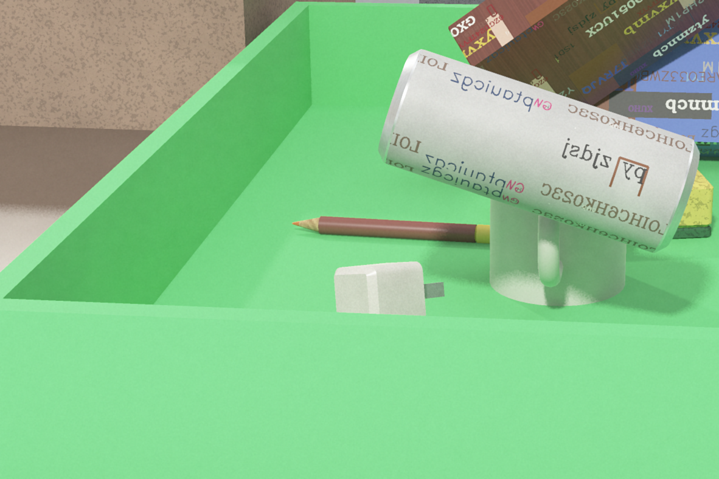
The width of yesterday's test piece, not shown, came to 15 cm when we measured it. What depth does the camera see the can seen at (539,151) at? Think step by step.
Actual size ≈ 5.2 cm
Edge pixels: (520, 208), (558, 95)
Size in pixels = √((558 − 520)² + (208 − 95)²) = 119 px
Focal length ≈ 1640 px
Distance from the camera = focal length × actual size / size in pixels = 1640 × 5.2 / 119 = 71.7 cm
